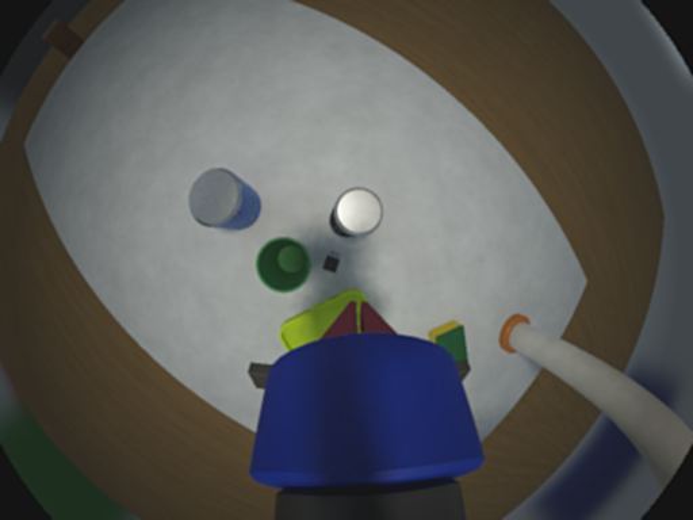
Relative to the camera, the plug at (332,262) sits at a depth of 37.7 centimetres.
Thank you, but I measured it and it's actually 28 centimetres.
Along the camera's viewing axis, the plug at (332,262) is 28 centimetres out.
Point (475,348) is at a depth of 32.3 centimetres.
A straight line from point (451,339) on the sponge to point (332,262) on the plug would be 18.3 centimetres long.
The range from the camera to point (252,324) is 28.2 centimetres.
